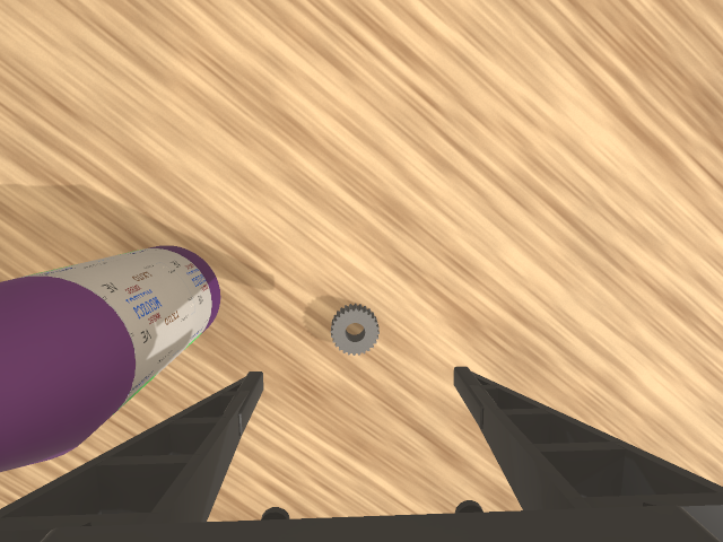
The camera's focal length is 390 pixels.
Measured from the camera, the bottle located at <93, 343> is 4.4 in away.
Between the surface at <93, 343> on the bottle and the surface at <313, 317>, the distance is 4.7 in.
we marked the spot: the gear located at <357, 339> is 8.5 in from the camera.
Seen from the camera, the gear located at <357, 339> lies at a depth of 8.5 in.
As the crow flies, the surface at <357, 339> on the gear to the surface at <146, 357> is 4.3 in.
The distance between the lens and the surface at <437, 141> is 8.2 in.
